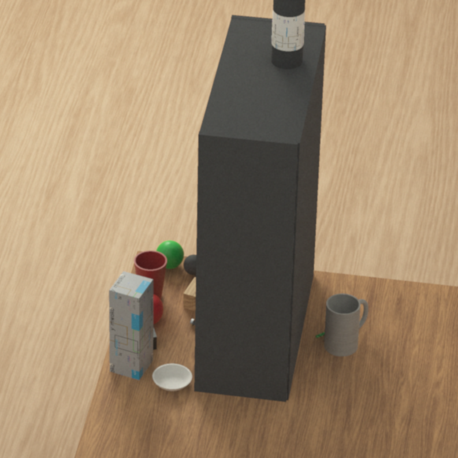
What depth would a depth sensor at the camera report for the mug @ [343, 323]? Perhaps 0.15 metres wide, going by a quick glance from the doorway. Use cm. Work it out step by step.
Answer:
True size ≈ 7.4 cm
Endpoints: (325, 323), (362, 325)
Apparent size = √((362 − 325)² + (325 − 323)²) = 37 px
Focal length ≈ 2590 px
Depth = focal length × true size ÷ apparent size = 2590 × 7.4 ÷ 37 = 518.0 cm
